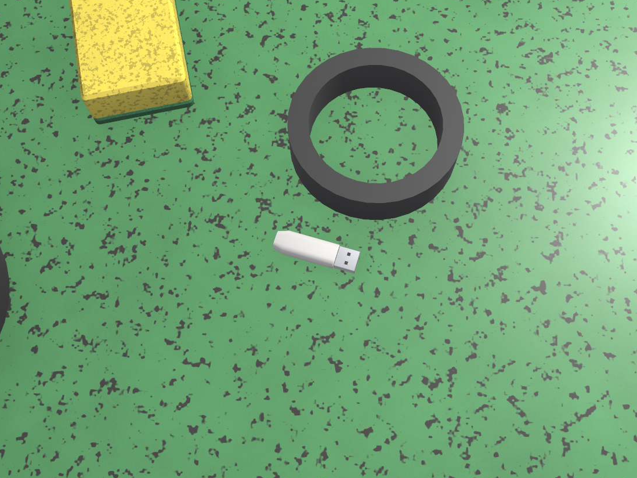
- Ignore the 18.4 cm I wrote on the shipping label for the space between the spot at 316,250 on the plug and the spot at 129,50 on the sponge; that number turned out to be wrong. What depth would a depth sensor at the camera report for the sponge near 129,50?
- 42.6 cm
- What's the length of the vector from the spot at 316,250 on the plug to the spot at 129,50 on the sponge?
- 16 cm
